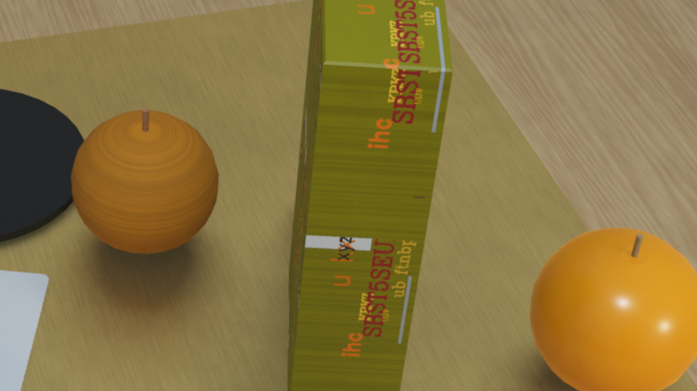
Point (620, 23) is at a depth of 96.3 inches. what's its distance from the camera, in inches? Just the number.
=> 96.3
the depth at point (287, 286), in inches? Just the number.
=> 32.8
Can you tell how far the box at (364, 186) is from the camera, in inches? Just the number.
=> 25.8
